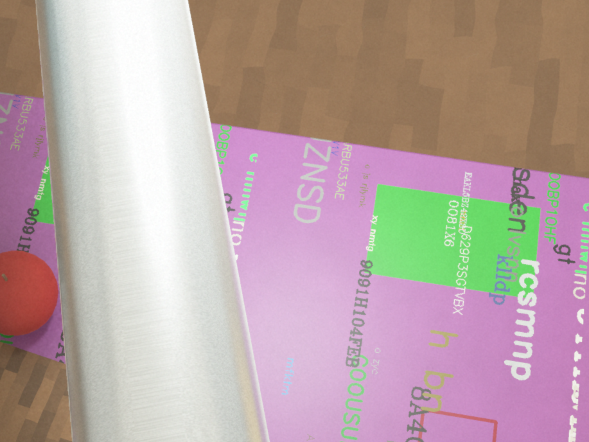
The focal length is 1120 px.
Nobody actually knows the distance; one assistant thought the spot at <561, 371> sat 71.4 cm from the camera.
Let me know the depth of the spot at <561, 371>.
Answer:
89.4 cm
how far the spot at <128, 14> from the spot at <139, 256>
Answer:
12.2 cm
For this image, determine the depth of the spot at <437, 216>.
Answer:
94.5 cm
